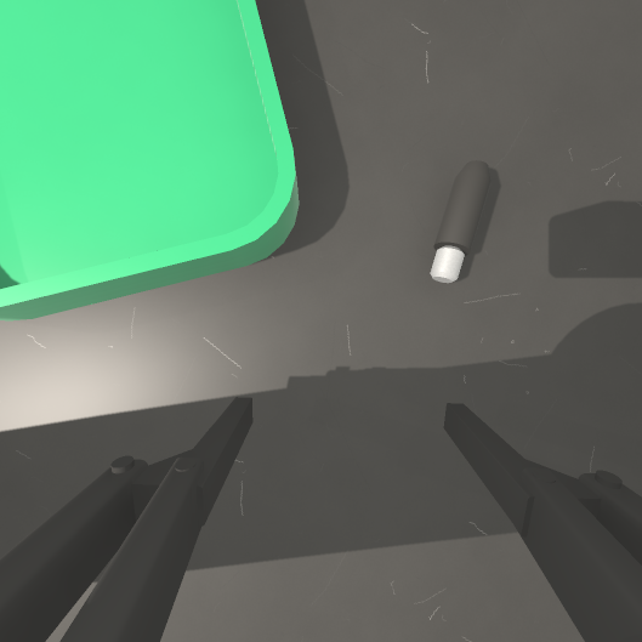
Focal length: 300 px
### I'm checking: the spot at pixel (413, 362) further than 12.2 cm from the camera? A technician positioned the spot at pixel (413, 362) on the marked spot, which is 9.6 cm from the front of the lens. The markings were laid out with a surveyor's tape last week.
No

